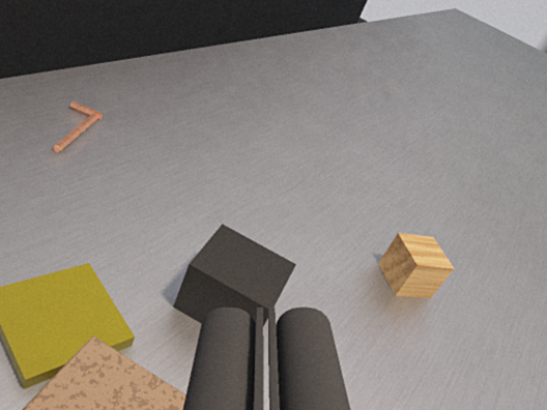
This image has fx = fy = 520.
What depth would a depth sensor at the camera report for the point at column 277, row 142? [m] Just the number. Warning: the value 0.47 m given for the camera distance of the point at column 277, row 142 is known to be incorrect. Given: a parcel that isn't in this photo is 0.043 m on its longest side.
0.431
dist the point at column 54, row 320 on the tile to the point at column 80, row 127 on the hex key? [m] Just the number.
0.159
